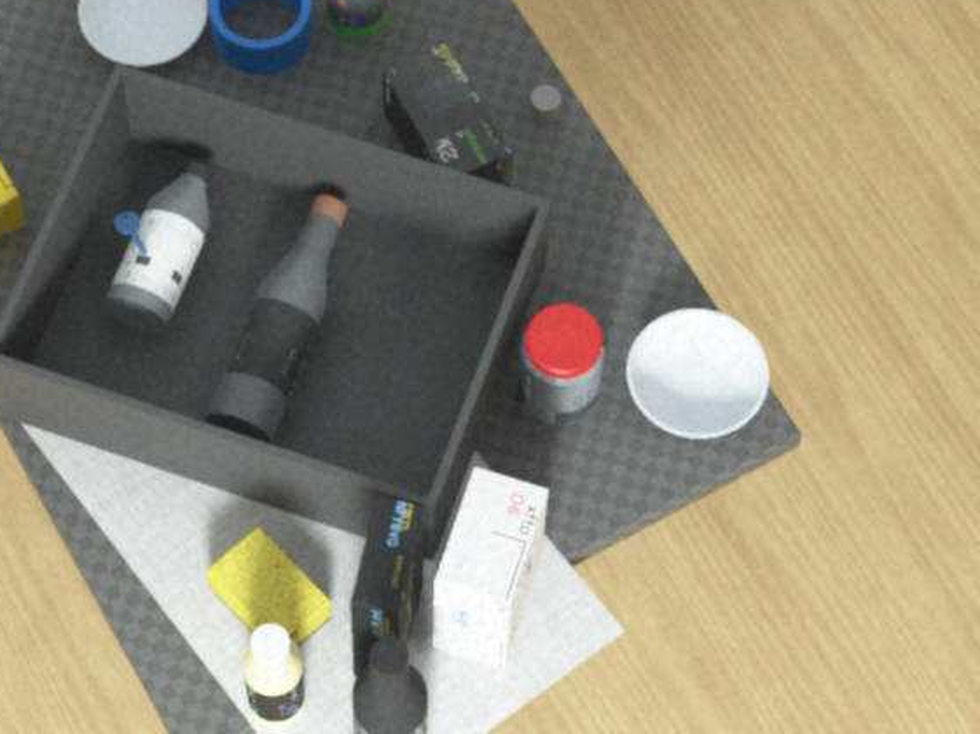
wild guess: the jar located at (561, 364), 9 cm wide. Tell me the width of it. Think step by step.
Depth ≈ 266.4 cm
Endpoints: (522, 361), (602, 367)
Size in the image = √((602 - 522)² + (367 - 361)²) = 80 px
Focal length ≈ 3160 px
Actual size = depth × size in the image / focal length = 266.4 × 80 / 3160 = 6.7 cm
